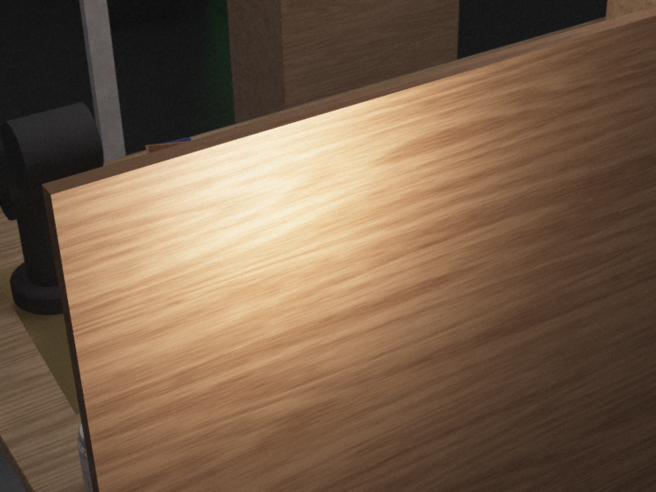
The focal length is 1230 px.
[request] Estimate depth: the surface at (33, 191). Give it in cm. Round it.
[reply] 170 centimeters.
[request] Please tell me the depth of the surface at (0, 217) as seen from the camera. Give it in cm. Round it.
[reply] 206 centimeters.
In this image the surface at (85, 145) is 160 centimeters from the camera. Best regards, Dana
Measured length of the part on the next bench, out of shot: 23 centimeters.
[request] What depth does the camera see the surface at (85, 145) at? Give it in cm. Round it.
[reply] 160 centimeters.
